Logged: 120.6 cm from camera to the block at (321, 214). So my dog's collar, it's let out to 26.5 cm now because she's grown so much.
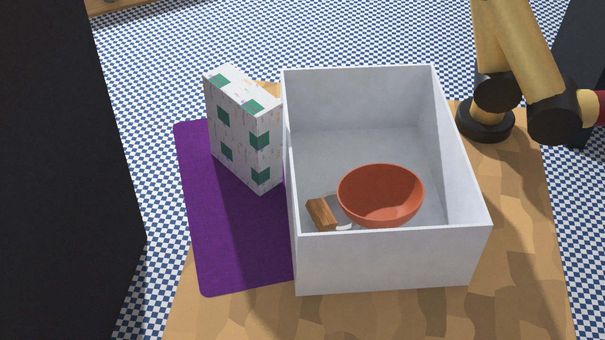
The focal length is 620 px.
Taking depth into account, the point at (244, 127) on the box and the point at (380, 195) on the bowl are 31.4 cm apart.
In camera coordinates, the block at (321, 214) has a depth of 120.6 cm.
